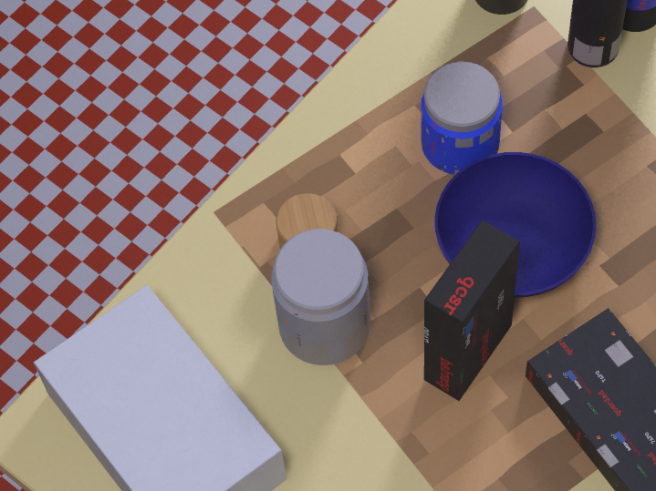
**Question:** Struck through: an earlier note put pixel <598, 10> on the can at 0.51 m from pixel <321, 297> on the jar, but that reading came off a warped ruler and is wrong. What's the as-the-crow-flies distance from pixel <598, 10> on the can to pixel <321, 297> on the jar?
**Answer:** 0.41 m.

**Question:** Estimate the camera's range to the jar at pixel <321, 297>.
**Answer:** 1.71 m.

